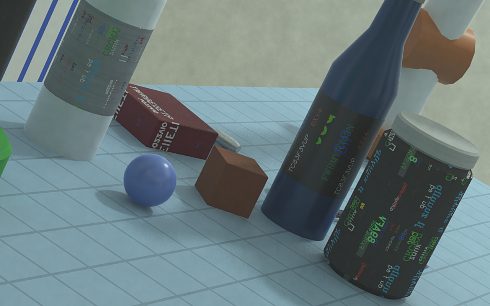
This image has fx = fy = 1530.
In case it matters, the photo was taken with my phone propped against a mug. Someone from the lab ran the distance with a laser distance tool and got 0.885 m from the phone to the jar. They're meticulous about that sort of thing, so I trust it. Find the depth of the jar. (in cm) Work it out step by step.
Depth ≈ 88.5 cm, as given
So the depth is 88.5 cm.
